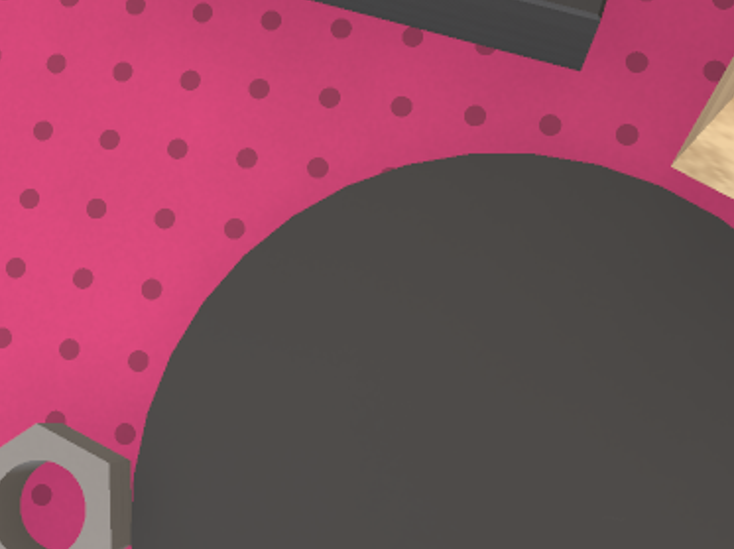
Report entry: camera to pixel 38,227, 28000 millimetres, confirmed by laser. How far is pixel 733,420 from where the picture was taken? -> 140 millimetres
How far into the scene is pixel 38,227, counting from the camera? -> About 154 millimetres, going by the photo. Is 28000 millimetres a typo?
